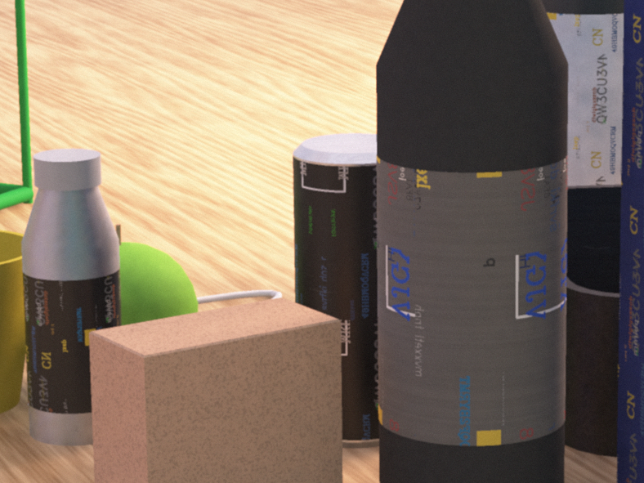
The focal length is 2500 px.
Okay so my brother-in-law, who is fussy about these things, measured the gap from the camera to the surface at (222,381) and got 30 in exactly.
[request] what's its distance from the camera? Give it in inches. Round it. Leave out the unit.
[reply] 30
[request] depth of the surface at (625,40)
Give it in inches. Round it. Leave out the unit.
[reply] 30
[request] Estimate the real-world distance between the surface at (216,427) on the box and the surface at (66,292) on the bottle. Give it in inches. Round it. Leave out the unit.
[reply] 5
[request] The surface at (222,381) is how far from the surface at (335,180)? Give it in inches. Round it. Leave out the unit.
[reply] 4
